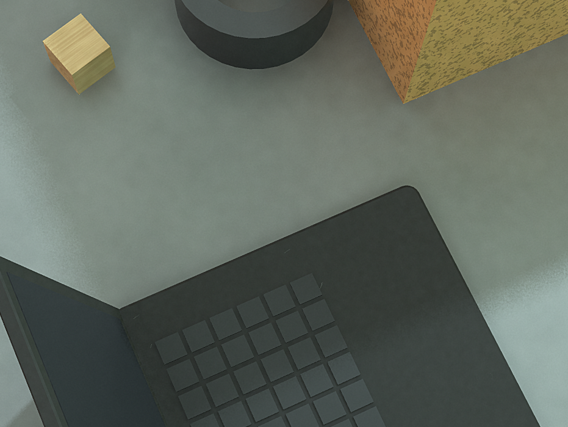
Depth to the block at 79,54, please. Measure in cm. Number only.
76.2

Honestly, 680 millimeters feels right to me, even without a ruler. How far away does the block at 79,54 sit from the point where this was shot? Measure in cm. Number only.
76.2

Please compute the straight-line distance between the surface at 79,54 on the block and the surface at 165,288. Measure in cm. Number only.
16.7

